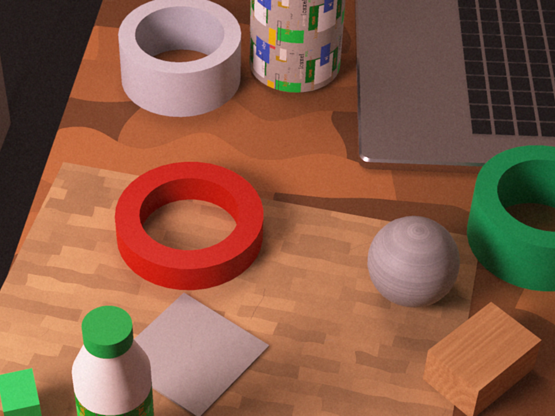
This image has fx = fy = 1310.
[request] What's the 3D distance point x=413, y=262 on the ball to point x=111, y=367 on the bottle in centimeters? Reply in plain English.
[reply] Estimated: 25.1 centimetres.
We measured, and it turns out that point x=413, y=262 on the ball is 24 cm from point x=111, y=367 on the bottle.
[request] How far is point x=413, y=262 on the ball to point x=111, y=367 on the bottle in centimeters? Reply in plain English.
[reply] The answer is 24 centimetres.
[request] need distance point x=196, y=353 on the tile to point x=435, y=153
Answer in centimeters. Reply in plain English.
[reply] 26.2 centimetres
